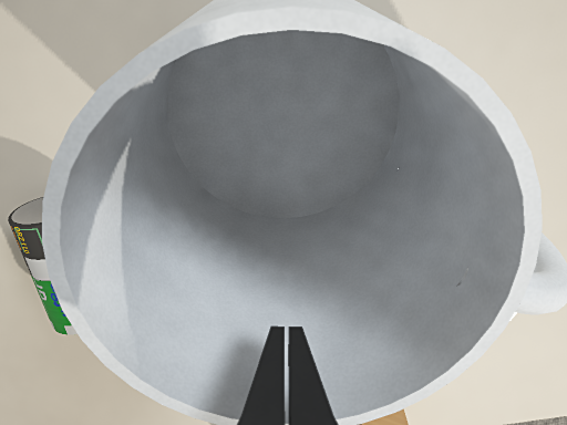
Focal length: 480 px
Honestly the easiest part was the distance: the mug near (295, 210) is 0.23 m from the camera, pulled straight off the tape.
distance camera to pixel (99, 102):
0.09 m
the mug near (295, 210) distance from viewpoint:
0.23 m
